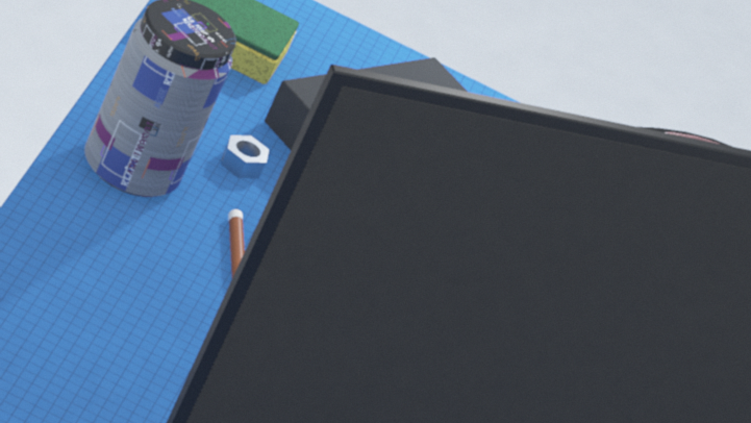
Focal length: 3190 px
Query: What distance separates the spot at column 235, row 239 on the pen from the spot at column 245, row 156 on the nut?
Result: about 0.1 m
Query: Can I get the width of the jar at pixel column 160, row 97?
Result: about 0.08 m
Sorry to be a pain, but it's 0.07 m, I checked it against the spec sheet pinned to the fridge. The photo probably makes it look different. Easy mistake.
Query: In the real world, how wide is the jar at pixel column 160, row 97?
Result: 0.07 m
